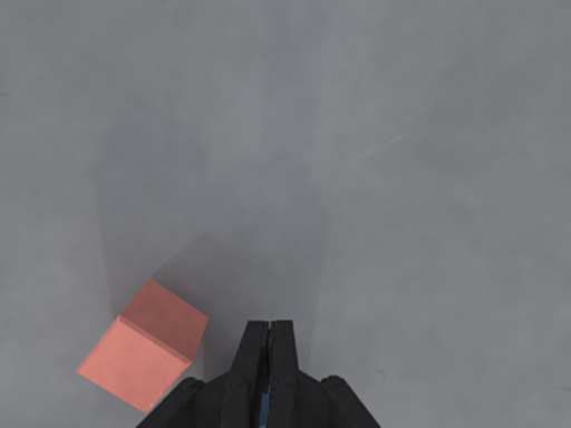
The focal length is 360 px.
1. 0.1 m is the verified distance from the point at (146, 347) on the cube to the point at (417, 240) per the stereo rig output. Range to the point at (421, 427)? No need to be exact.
0.16 m
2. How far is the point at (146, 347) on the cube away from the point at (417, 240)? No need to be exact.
0.1 m
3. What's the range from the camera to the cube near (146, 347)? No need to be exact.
0.11 m
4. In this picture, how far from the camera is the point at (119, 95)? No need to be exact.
0.12 m
